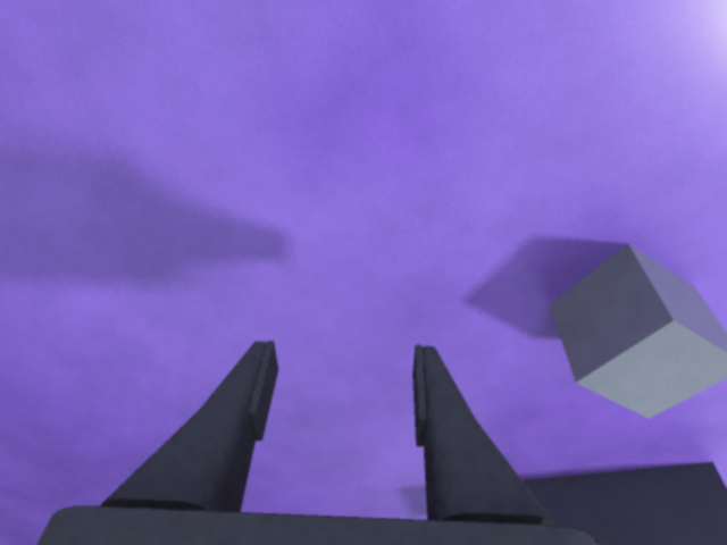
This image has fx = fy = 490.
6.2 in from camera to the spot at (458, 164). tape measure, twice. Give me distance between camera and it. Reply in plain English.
The z-distance from the camera to the spot at (458, 164) is 6.2 in.
